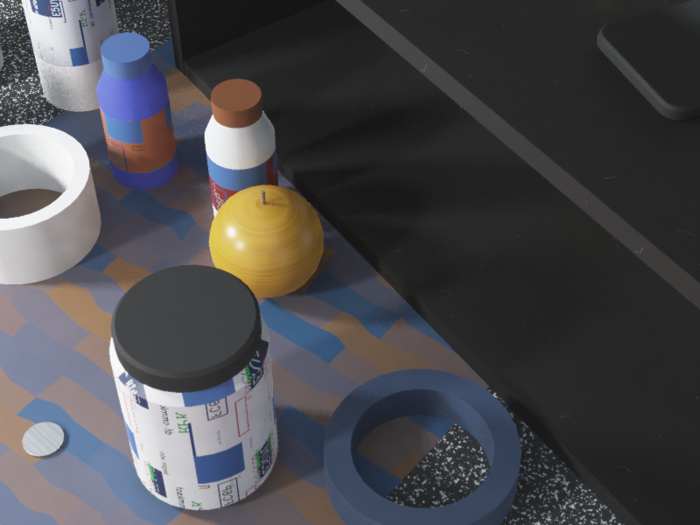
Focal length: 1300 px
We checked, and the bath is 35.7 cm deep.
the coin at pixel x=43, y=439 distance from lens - 71.8 cm
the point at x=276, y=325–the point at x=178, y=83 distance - 24.1 cm
